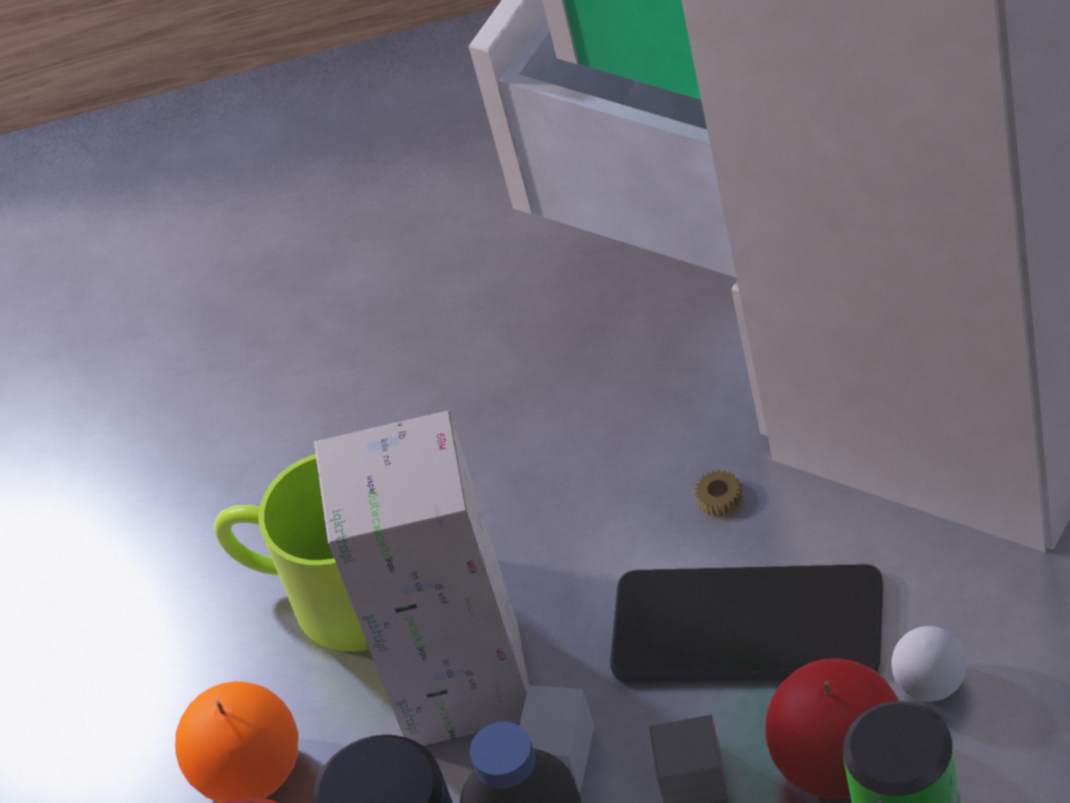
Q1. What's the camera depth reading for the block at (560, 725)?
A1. 1.72 m.

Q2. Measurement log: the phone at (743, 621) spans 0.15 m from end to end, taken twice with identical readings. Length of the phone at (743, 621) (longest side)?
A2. 0.15 m.

